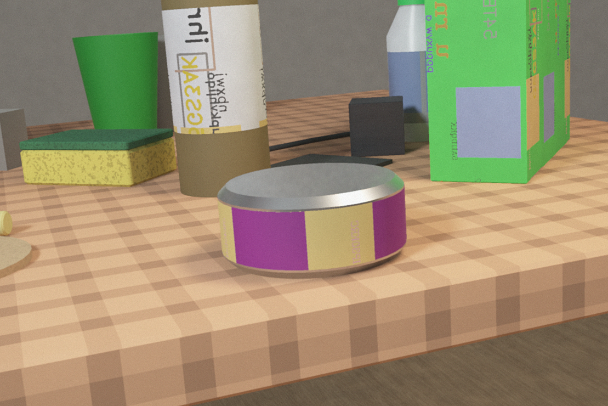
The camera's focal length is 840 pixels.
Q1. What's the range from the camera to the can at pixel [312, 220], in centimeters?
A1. The depth is 34.4 centimeters.

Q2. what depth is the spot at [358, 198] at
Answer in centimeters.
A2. I'd say 34.9 centimeters.

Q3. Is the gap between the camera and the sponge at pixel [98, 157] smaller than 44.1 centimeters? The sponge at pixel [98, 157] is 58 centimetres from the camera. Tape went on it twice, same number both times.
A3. no

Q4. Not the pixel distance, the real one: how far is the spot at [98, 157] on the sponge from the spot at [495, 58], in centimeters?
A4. 27.3 centimeters

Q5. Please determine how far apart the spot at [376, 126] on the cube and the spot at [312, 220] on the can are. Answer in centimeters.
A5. I get 29.3 centimeters.

